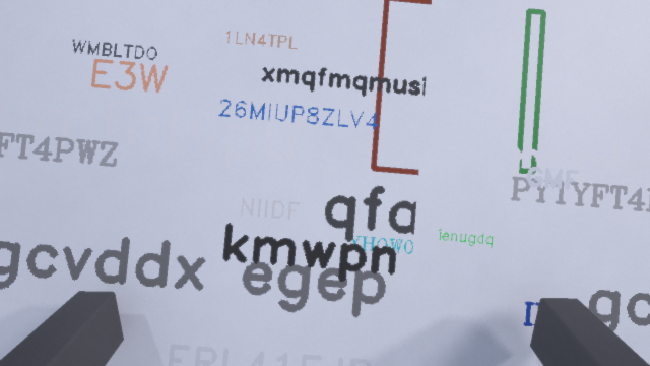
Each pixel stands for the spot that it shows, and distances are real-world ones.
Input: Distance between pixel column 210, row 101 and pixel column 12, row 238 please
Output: 65 mm
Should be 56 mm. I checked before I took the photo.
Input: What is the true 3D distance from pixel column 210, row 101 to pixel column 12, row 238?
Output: 56 mm
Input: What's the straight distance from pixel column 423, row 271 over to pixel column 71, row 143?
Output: 88 mm
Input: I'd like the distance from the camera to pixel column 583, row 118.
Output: 96 mm
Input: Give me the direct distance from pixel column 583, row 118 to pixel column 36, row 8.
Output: 134 mm
